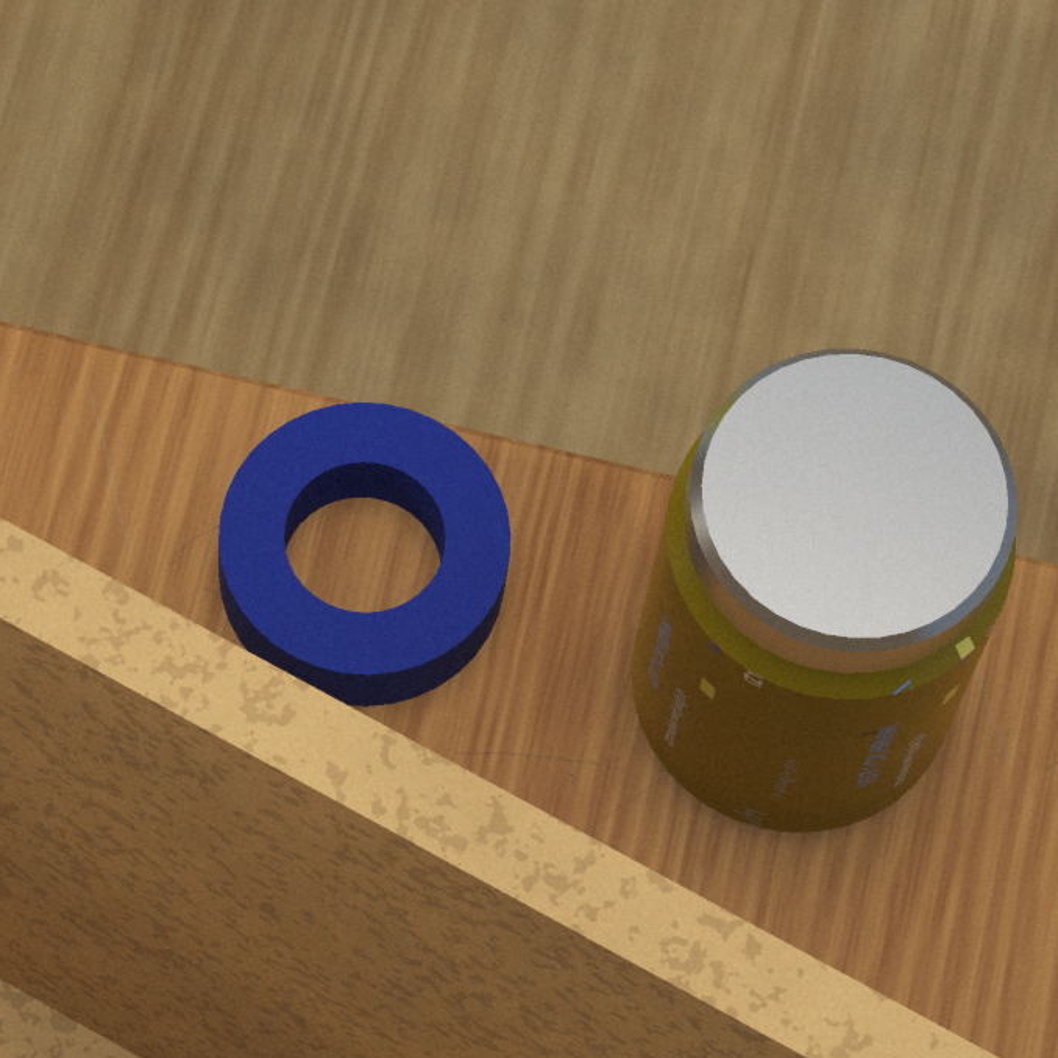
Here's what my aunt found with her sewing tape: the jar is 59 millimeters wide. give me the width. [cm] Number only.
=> 5.9
